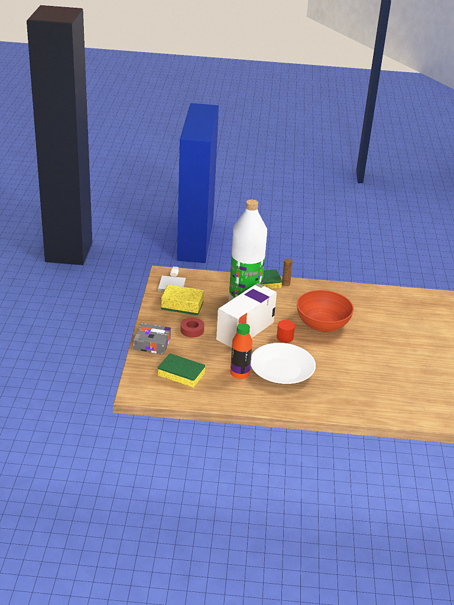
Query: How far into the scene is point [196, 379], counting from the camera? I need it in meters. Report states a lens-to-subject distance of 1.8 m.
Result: 1.8
